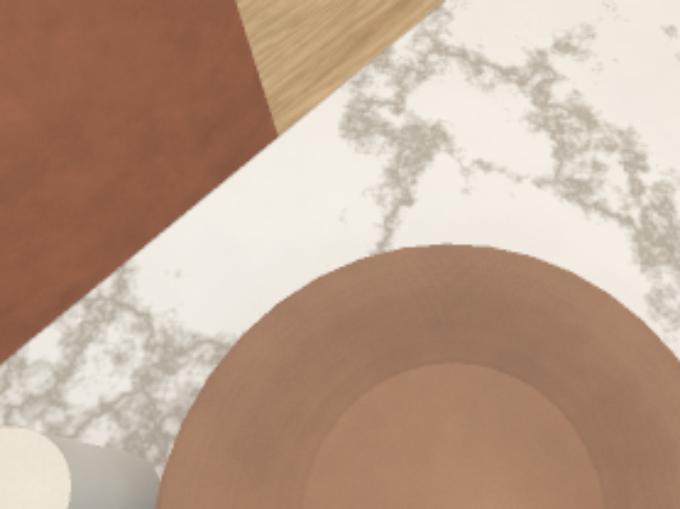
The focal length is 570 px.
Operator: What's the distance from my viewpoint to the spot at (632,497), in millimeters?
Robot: 167
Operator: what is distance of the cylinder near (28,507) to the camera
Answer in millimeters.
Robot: 144
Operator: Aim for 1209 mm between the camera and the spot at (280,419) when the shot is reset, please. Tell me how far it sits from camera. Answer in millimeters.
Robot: 190
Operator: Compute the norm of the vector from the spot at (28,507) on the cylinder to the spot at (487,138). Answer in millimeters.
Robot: 199
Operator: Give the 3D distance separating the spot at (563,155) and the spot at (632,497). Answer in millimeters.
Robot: 141
